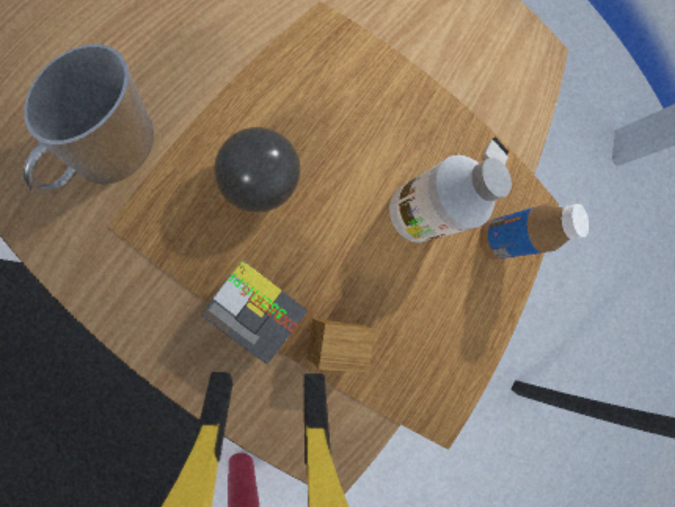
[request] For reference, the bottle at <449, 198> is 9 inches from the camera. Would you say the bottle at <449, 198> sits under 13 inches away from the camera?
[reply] yes
